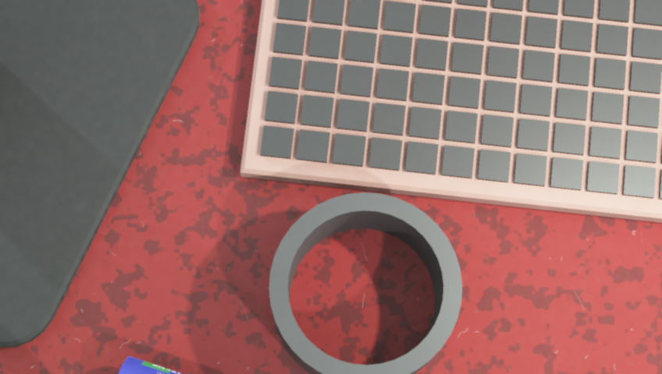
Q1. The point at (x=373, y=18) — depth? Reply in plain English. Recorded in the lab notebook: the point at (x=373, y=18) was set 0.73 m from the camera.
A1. The point at (x=373, y=18) sits 0.73 m from the camera.

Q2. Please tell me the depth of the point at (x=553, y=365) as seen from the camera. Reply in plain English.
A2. The camera is separated from the point at (x=553, y=365) by 0.708 m.

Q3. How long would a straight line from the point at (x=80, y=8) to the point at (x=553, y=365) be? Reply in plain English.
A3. The segment joining the point at (x=80, y=8) and the point at (x=553, y=365) has a length of 0.316 m.

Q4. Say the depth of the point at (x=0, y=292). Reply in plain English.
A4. Relative to the camera, the point at (x=0, y=292) sits at a depth of 0.702 m.

